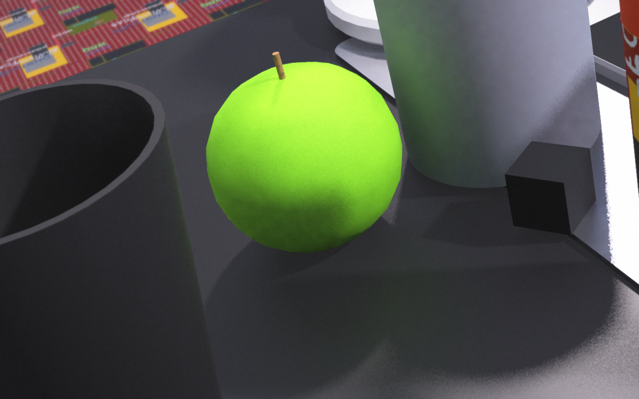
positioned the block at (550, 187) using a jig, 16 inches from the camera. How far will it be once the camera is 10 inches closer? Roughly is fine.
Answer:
6 inches
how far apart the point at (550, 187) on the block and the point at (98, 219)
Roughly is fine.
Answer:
roughly 7 inches
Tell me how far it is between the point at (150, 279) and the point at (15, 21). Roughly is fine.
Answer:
roughly 111 inches
